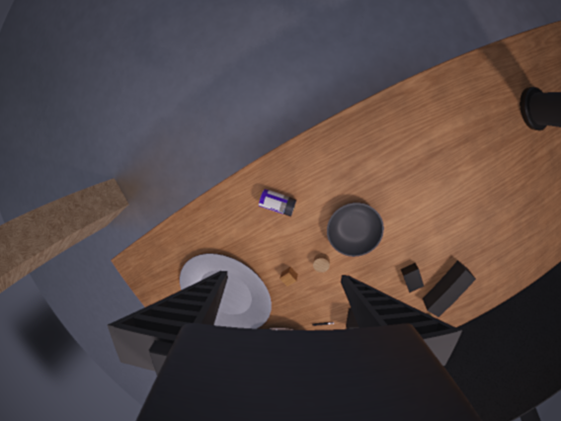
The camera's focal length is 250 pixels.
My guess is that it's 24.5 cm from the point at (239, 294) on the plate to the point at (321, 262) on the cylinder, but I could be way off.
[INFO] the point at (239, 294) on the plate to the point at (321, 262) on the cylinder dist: 21.6 cm
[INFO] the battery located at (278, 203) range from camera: 42.3 cm
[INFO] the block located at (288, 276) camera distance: 47.7 cm
